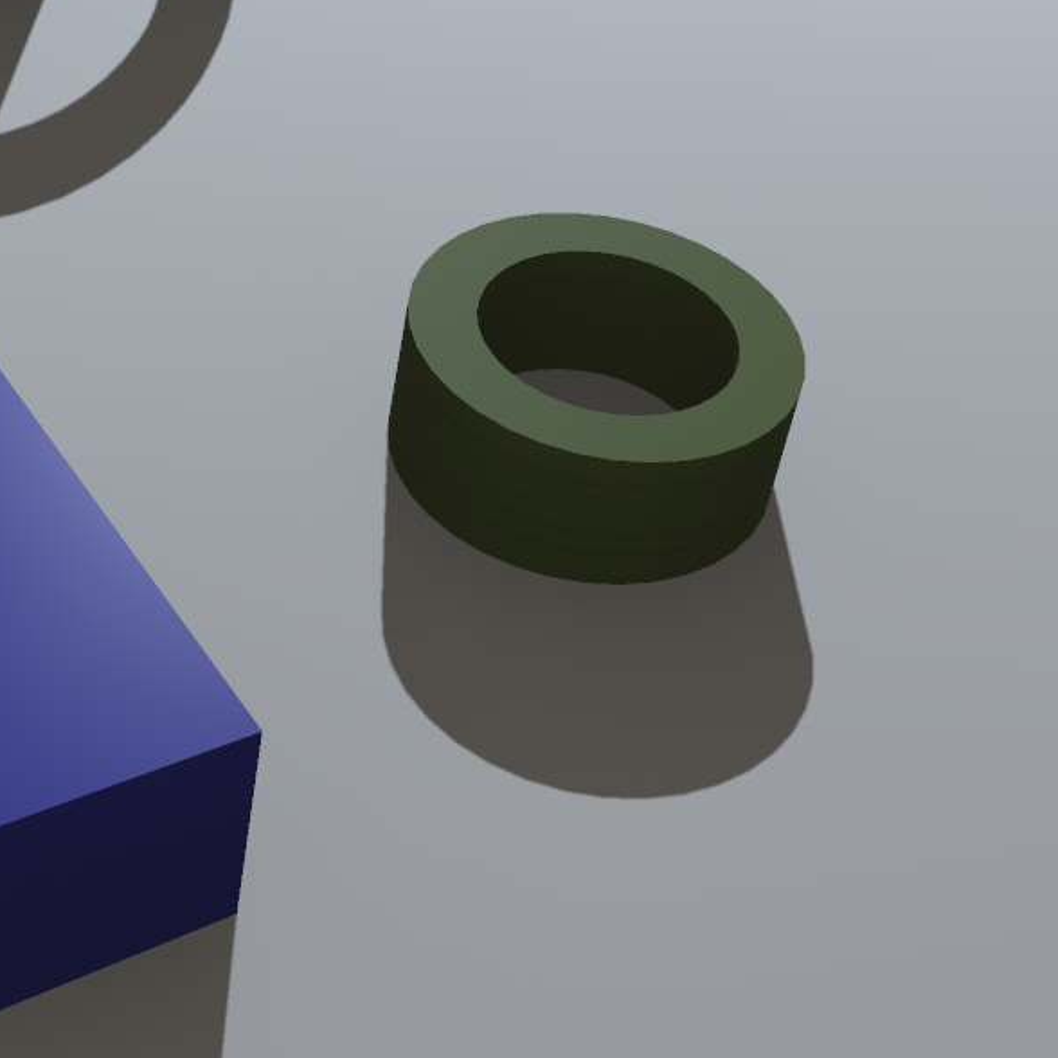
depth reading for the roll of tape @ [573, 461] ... 271 millimetres
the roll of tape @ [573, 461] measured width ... 46 millimetres
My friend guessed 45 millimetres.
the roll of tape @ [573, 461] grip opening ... 46 millimetres
